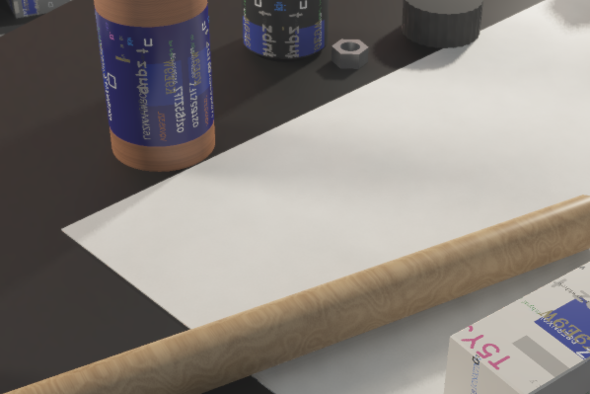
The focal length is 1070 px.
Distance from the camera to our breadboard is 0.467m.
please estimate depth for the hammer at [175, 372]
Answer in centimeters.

40.2 centimeters.

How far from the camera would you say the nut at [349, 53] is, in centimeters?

63.9 centimeters.

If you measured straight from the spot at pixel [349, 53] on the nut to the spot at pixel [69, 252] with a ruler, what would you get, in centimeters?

22.5 centimeters.

